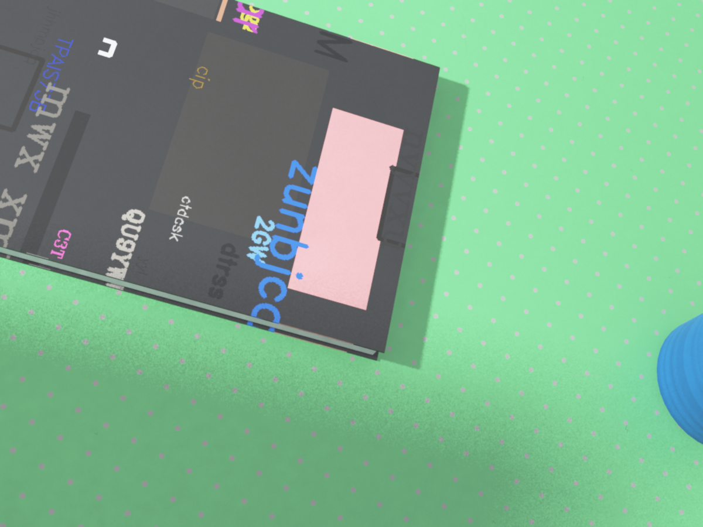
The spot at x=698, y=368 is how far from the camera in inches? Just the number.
13.1
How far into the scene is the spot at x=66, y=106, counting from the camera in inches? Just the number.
12.9
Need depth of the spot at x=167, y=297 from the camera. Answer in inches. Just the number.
12.6
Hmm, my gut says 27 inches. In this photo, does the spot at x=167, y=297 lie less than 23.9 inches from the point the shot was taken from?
yes
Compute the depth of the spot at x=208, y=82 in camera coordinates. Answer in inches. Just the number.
13.6
